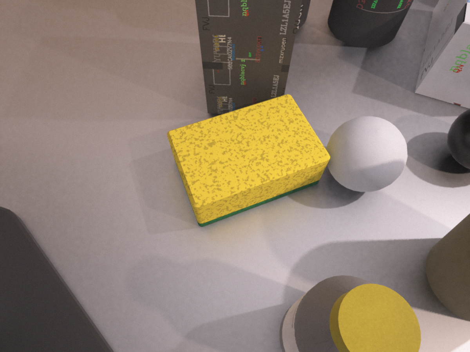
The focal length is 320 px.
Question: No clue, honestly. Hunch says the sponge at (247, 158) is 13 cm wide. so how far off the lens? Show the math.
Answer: Real size ≈ 10.3 cm
Endpoints: (182, 180), (314, 131)
Size in the image = √((314 - 182)² + (180 - 131)²) = 141 px
Distance = focal length · real size / size in the image = 320 · 10.3 / 141 = 23.4 cm
